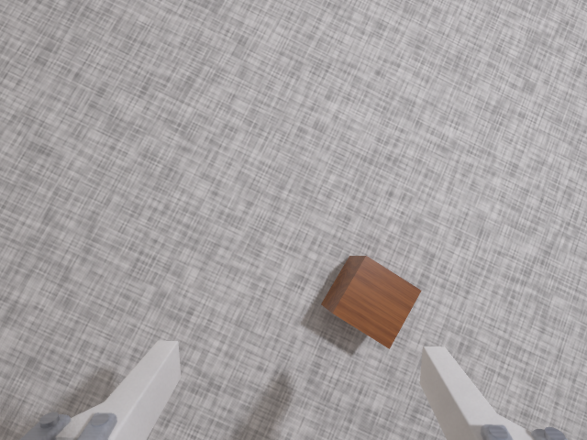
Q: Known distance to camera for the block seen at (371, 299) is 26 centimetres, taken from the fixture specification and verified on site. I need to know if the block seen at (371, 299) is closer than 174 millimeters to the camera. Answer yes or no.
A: No
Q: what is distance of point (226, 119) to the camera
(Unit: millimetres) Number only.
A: 317
